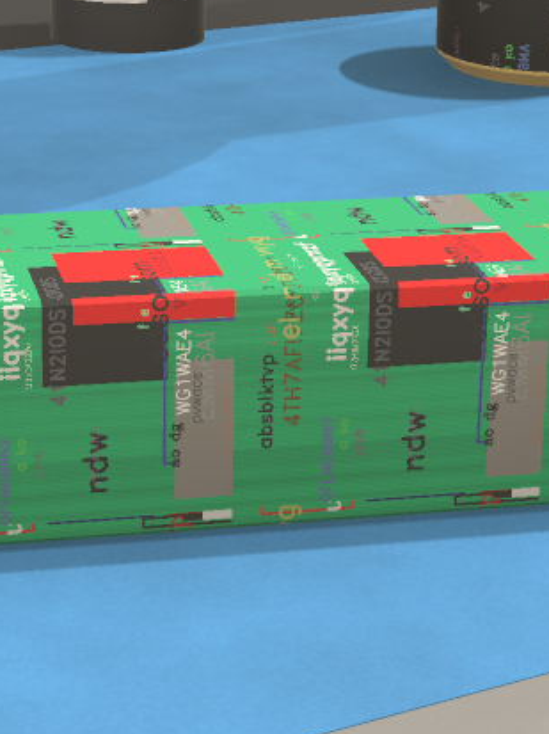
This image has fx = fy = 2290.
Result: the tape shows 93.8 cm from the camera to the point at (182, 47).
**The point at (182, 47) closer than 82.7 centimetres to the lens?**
no

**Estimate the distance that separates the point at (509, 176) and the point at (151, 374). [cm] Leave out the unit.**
31.4

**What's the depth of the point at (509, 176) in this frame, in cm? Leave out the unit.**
76.3

